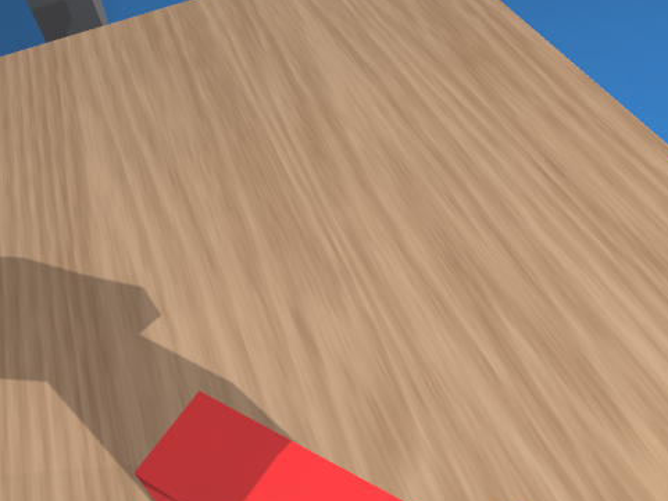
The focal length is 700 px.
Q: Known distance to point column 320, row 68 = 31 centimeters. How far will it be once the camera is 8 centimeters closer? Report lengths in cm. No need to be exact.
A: Going by the figure you gave, it's 23 centimeters.
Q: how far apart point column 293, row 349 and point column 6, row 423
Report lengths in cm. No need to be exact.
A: It comes to 9 centimeters.
